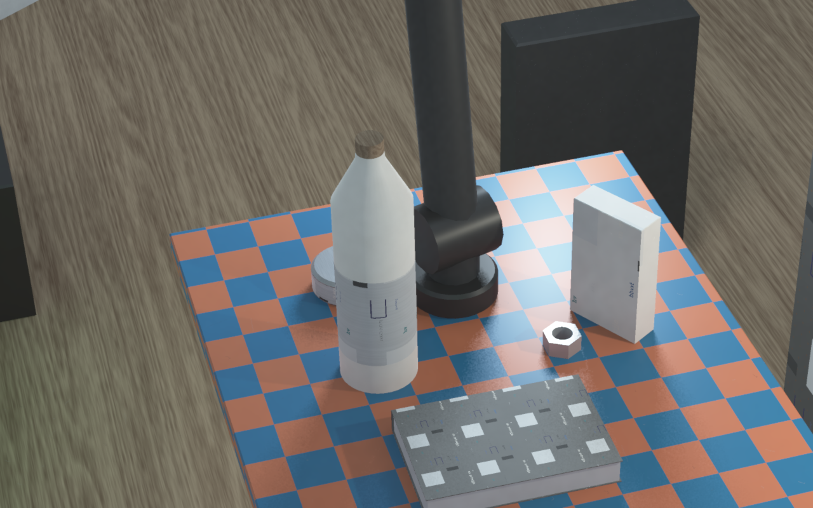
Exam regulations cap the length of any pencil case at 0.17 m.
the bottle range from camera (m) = 2.08
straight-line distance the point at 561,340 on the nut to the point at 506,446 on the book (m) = 0.22
